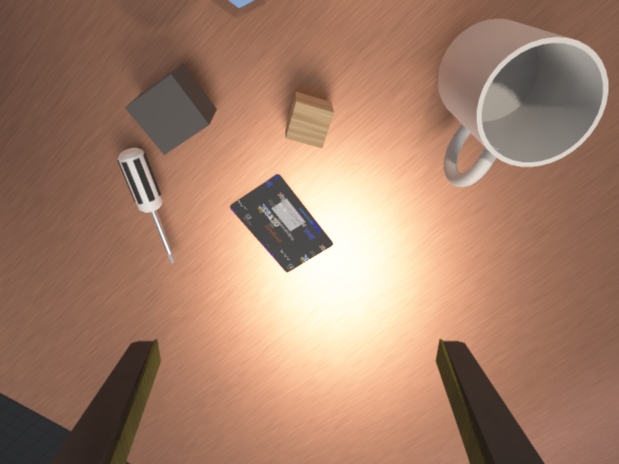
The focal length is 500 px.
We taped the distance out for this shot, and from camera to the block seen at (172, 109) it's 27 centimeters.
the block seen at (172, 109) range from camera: 27 centimeters
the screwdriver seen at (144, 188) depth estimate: 31 centimeters
